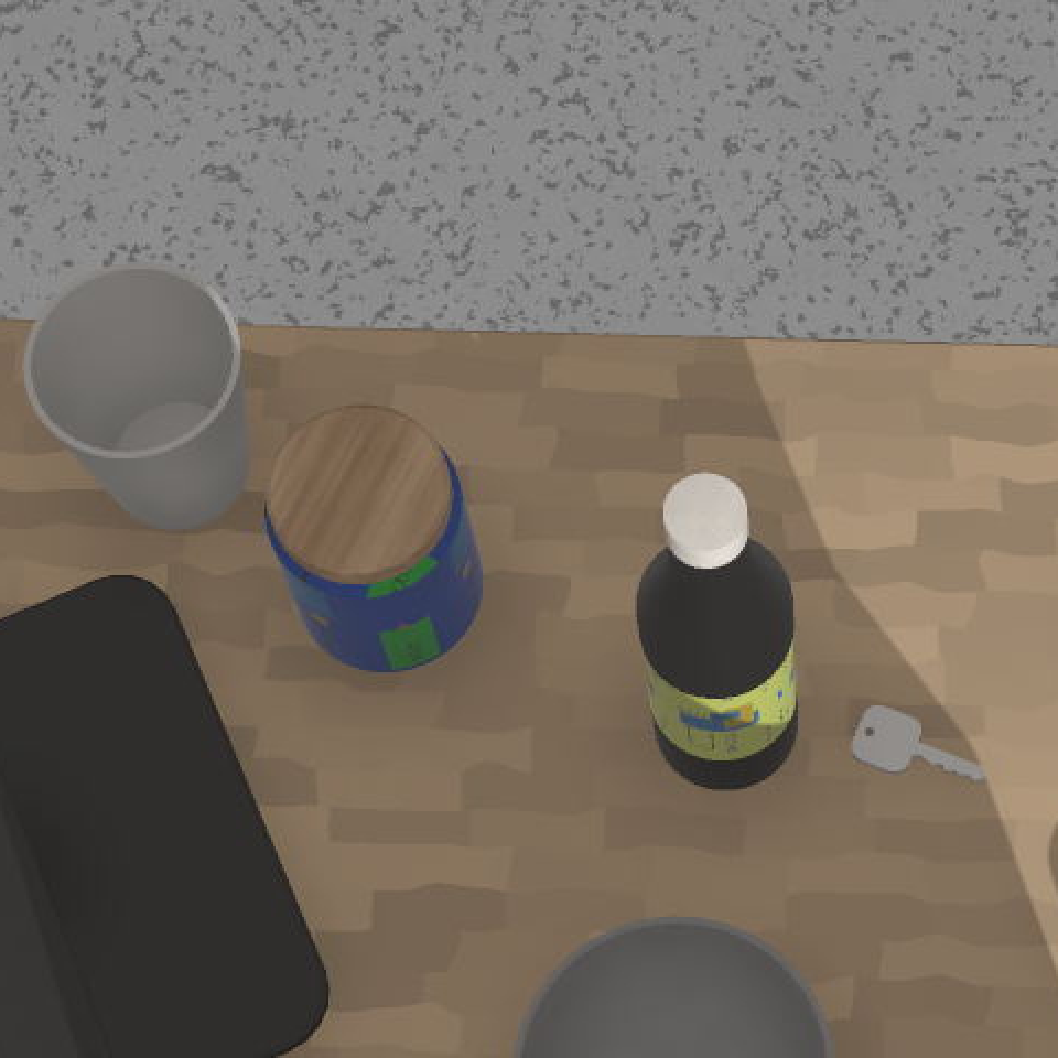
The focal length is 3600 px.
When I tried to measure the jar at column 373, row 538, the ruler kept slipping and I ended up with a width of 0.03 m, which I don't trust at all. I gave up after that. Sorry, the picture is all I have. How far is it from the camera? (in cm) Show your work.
Real size ≈ 7.6 cm
Opposite edges: (282, 569), (466, 507)
Apparent size = sqrt((466 - 282)^2 + (569 - 507)^2) = 194 px
Depth = focal length * real size / apparent size = 3600 * 7.6 / 194 = 141.0 cm
